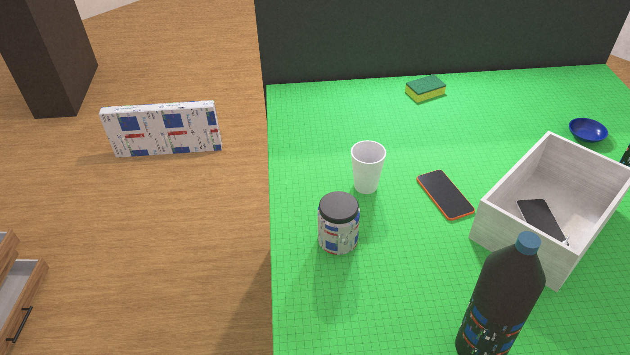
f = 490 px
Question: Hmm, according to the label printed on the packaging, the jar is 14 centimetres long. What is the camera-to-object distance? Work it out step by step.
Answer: True size = 14.0 cm (as stated)
Endpoints: (338, 191), (338, 254)
Apparent size = 254 − 191 = 63 px
Depth = focal length × true size / apparent size = 490 × 14.0 / 63 = 108.9 cm
